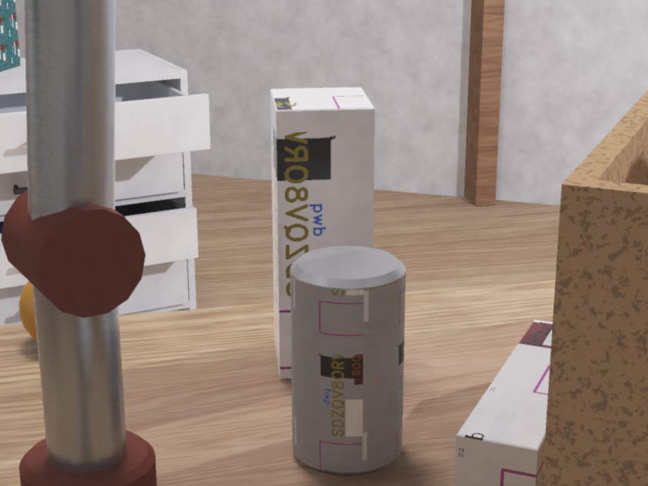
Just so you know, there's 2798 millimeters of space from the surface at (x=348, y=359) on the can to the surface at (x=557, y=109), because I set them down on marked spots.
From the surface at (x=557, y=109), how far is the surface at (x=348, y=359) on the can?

2798 millimeters

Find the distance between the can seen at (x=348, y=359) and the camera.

674 millimeters

